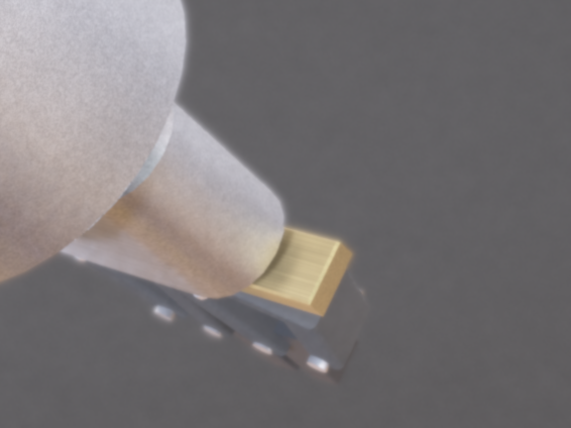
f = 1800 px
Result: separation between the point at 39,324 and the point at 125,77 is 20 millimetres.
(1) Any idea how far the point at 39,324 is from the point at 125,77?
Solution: It looks closer to 2082 millimetres, so I'd double-check that 20 millimetres.
